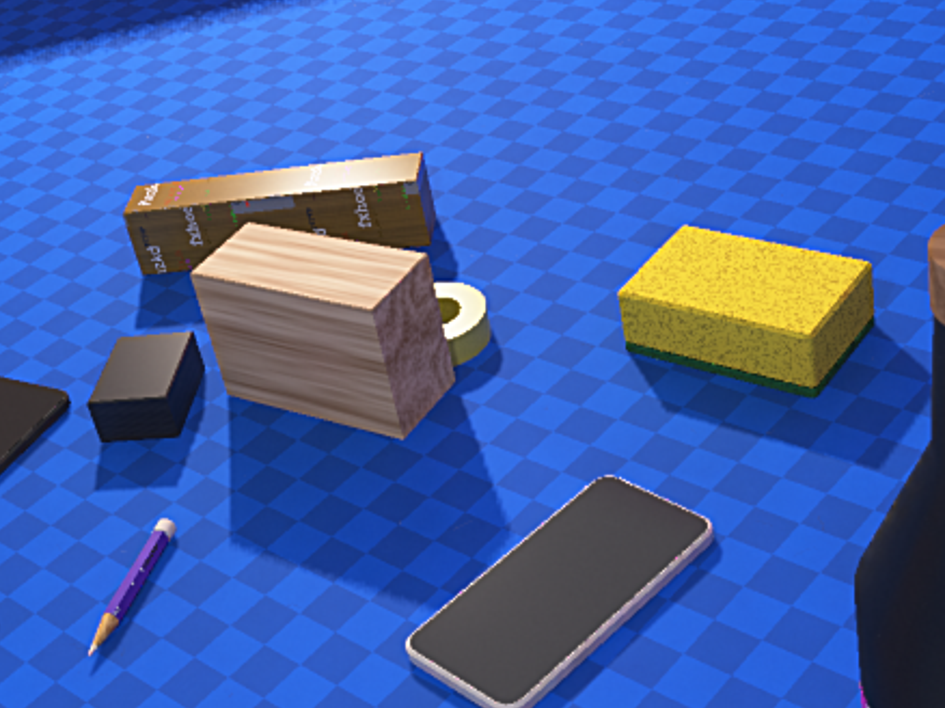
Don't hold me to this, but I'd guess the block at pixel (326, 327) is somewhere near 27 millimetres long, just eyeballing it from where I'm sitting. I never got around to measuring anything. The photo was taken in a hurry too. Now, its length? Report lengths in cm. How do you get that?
Distance from the camera ≈ 91.5 cm
Edges: (202, 309), (448, 352)
Span in pixels = √((448 - 202)² + (352 - 309)²) = 250 px
Focal length ≈ 1670 px
Real span = distance from the camera × span in pixels / focal length = 91.5 × 250 / 1670 = 13.7 cm
